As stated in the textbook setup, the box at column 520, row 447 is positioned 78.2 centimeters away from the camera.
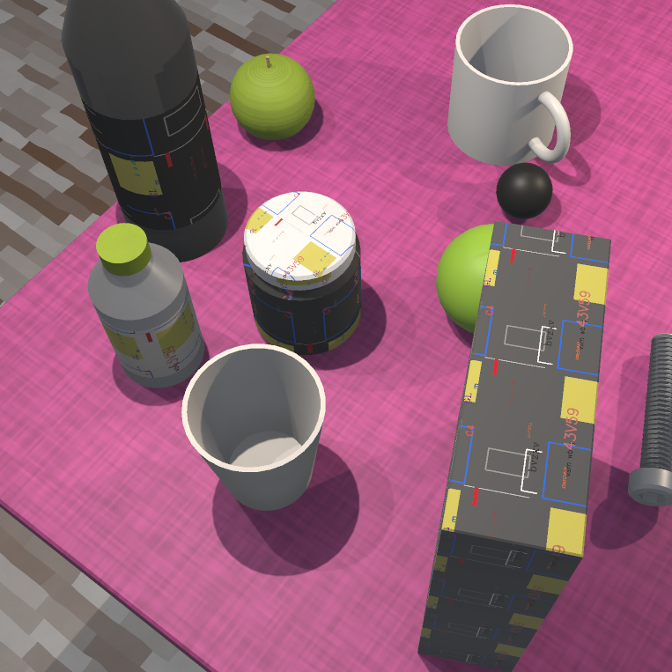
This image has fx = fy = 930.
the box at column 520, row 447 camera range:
78.2 centimeters
